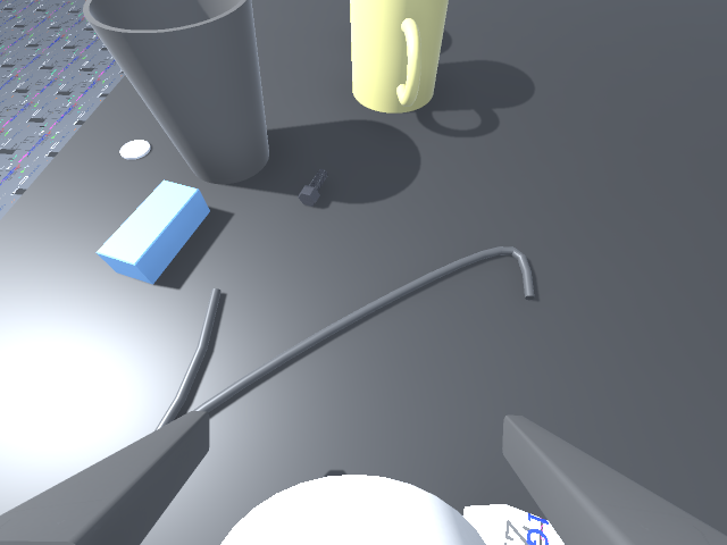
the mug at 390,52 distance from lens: 0.28m.
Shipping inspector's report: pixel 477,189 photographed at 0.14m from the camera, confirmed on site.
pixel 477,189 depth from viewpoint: 0.14m.
